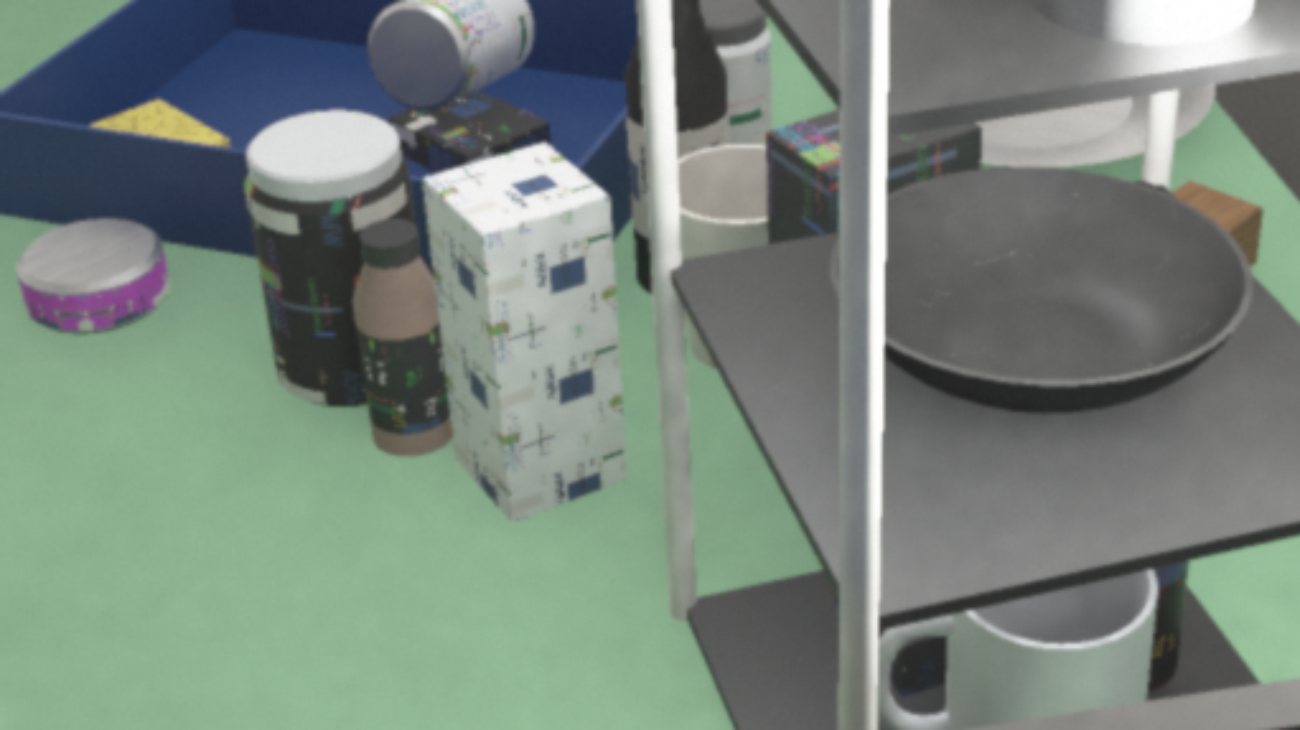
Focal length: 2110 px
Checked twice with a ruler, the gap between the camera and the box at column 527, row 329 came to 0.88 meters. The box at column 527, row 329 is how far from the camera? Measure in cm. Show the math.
Depth = 88.0 cm (from the question)
There's nothing to calculate: the depth is 88.0 cm.
